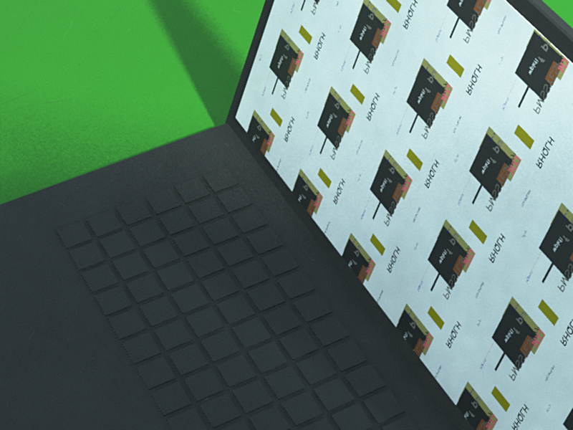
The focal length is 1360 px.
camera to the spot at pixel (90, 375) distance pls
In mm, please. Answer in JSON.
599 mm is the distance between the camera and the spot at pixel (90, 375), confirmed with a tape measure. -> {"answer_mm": 599}
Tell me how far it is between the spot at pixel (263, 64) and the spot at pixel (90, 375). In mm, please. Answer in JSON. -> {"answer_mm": 182}
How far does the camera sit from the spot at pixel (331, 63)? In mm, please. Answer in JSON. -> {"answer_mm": 630}
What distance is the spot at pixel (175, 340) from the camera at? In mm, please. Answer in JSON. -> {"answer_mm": 612}
